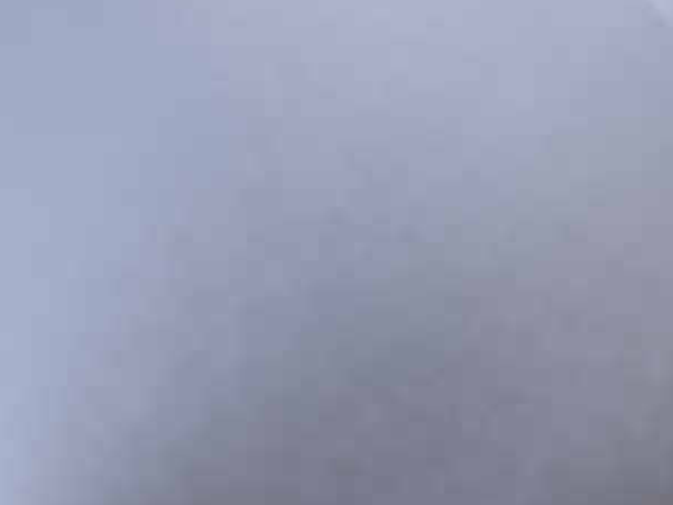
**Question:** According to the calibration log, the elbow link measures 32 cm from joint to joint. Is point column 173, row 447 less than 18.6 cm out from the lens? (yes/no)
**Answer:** yes

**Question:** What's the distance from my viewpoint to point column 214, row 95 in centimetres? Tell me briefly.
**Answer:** Looks like 15.3 cm.

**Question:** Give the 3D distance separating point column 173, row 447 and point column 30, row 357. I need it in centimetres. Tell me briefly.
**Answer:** They're about 1.9 cm apart.

